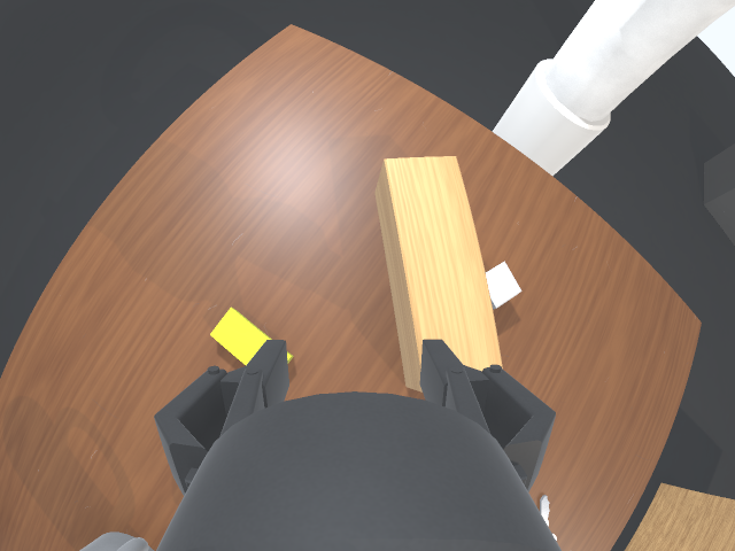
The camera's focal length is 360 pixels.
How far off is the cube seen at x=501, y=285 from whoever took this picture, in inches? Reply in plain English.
Somewhere near 8.2 in.
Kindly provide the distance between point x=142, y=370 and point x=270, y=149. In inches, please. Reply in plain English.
It comes to 6.9 in.
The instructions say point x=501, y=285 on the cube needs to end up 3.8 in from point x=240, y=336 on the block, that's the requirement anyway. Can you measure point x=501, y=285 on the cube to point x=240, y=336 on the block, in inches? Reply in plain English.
Approximately 6.2 in.
